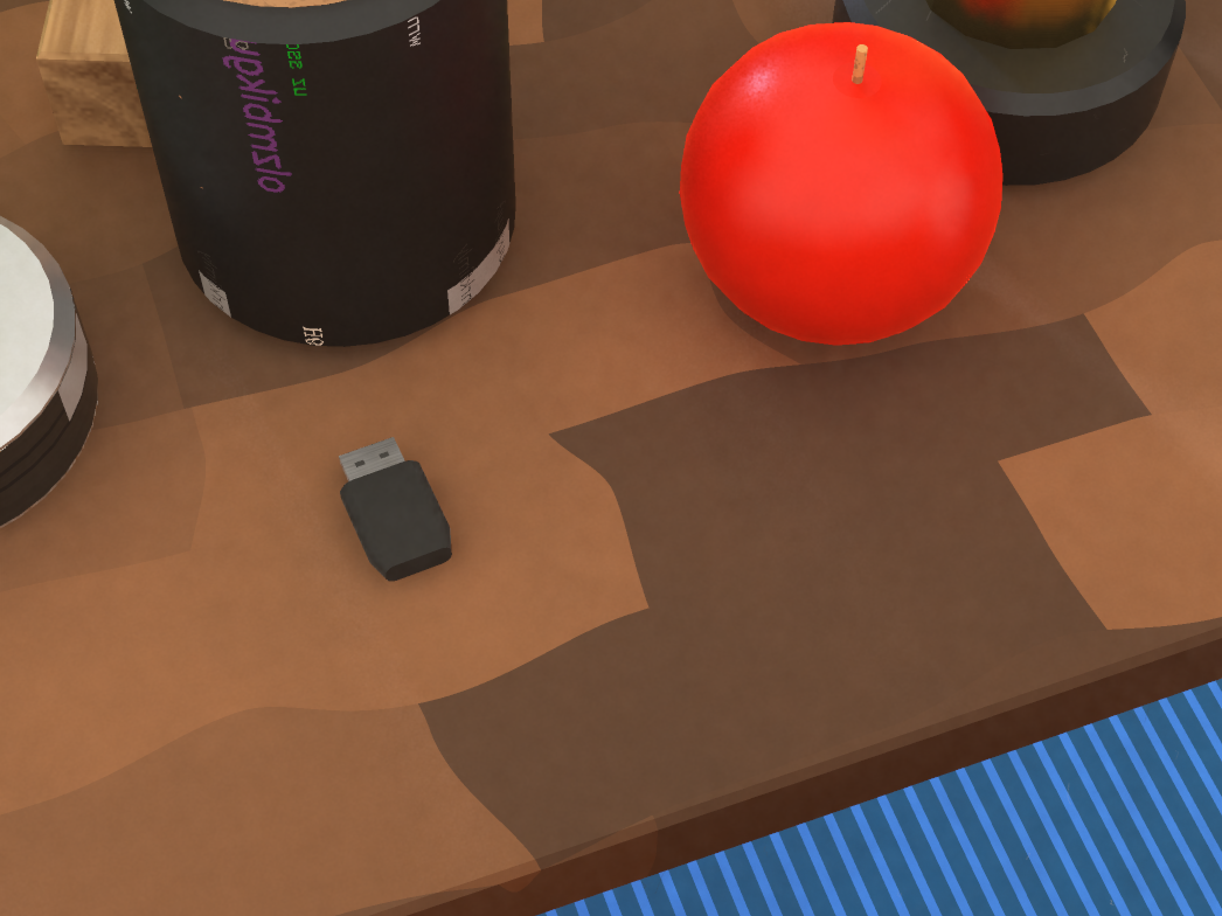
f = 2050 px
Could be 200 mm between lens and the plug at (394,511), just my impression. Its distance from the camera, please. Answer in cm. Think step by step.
Real size ≈ 2.0 cm
Edges: (354, 525), (432, 491)
Size in the image = √((432 - 354)² + (525 - 491)²) = 85 px
Depth = focal length · real size / size in the image = 2050 · 2.0 / 85 = 48.2 cm
